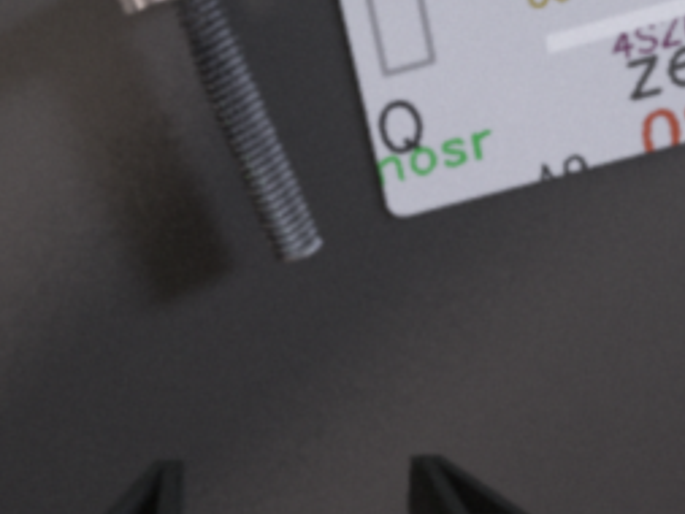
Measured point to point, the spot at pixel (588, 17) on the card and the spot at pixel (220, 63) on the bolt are 7 centimeters apart.
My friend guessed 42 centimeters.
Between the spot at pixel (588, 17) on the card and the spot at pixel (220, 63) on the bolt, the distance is 7 centimeters.
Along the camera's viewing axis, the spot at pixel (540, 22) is 17 centimeters out.
